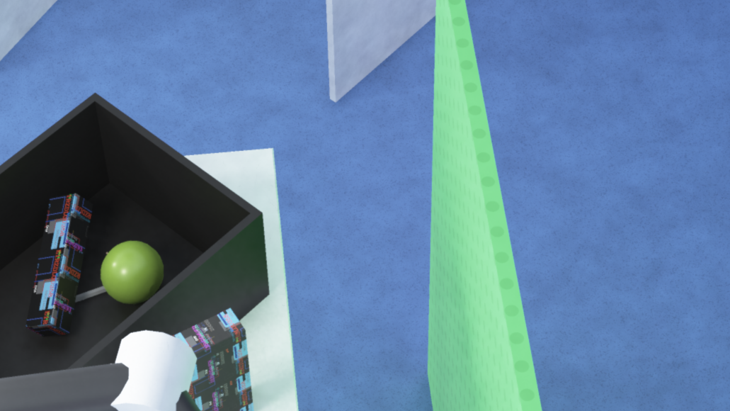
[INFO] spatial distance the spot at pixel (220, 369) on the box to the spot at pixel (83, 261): 1.1 feet
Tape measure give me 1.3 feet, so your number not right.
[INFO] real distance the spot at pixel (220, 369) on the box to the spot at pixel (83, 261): 1.3 feet
